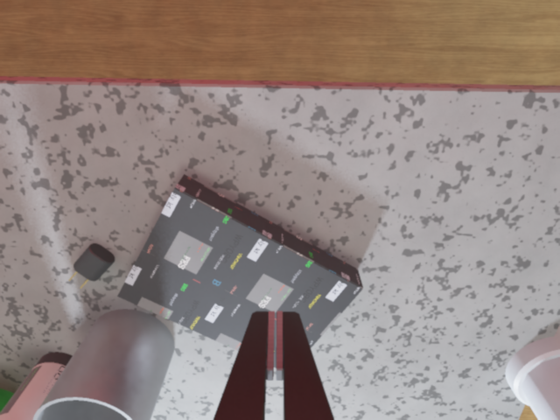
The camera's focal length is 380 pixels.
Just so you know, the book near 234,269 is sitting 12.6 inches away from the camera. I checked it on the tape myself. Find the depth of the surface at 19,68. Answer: ~39.2 inches
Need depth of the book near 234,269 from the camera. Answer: 12.6 inches
